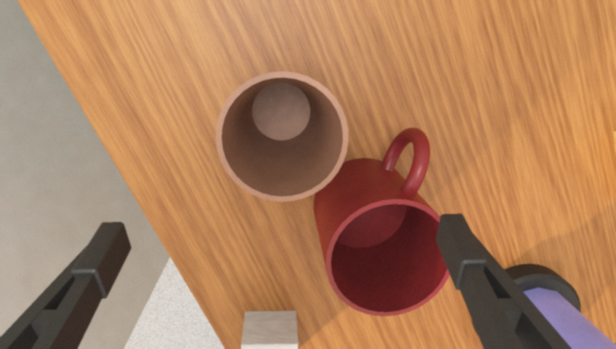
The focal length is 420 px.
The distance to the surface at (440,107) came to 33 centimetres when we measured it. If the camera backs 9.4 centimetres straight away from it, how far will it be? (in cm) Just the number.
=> 42.4
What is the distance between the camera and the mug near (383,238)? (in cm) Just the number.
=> 35.6
